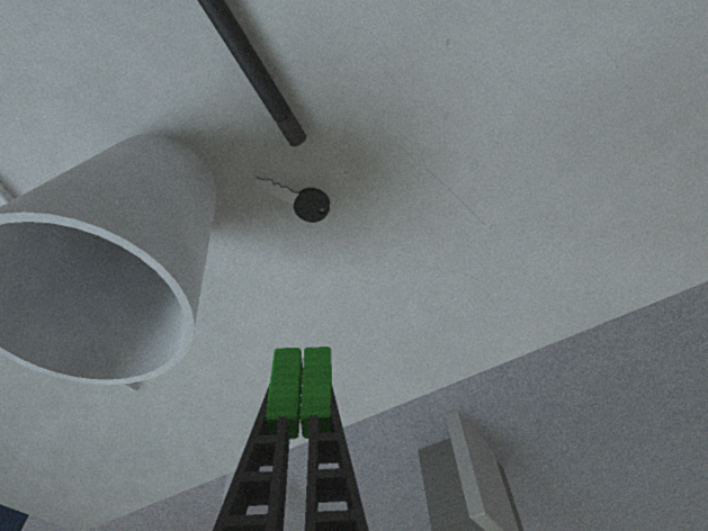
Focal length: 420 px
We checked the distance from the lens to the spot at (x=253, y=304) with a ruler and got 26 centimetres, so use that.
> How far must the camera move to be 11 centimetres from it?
That comes to 15 centimetres.
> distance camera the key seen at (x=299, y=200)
21.4 centimetres from the camera.
